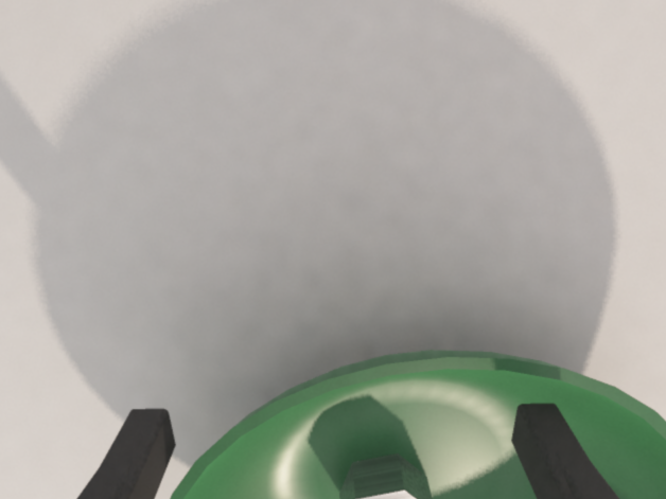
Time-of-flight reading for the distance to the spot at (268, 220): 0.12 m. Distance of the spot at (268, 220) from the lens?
0.12 m
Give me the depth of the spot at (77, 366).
0.138 m
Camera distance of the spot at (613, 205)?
0.12 m
